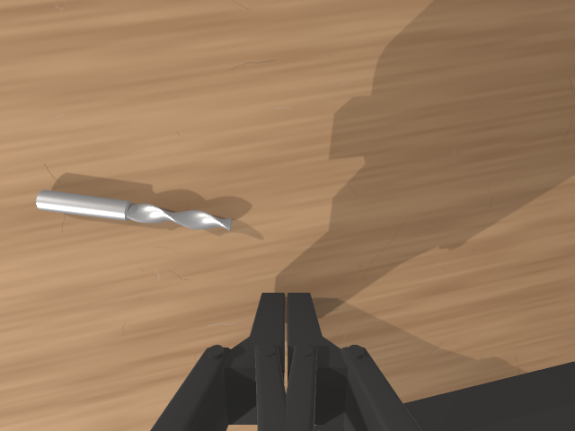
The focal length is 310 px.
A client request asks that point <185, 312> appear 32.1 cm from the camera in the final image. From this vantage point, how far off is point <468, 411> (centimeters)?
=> about 96.6 cm
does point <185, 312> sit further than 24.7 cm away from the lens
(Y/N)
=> N
